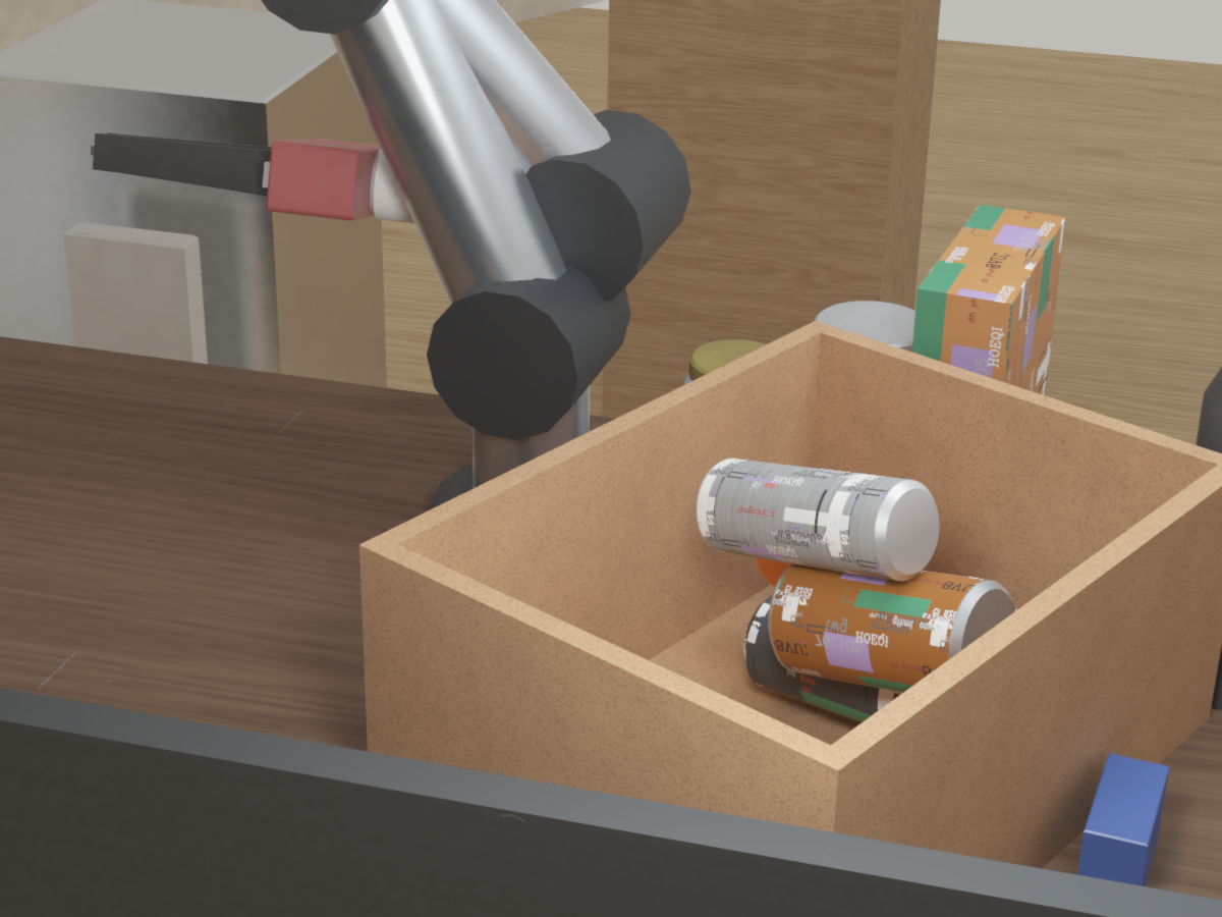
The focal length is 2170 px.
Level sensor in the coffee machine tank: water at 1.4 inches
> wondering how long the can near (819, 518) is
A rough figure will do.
~5 inches
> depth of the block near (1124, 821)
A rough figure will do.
~44 inches
